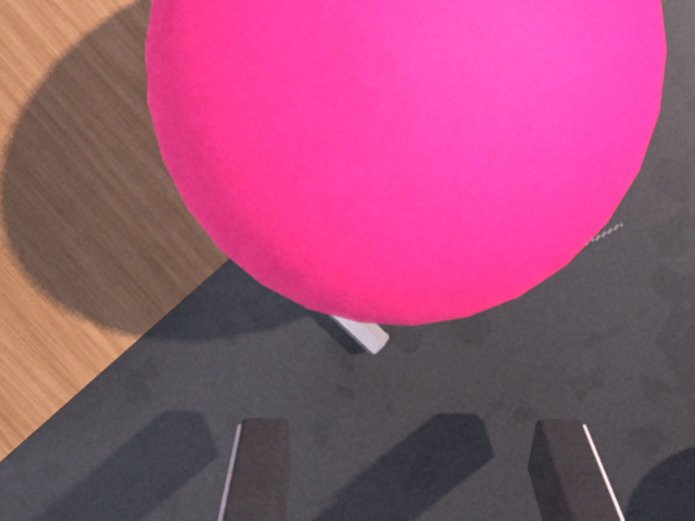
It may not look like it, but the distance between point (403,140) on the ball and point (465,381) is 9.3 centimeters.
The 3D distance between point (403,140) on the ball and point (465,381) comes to 9.3 centimeters.
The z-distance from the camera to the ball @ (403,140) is 6.9 centimeters.
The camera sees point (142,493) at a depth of 16.8 centimeters.
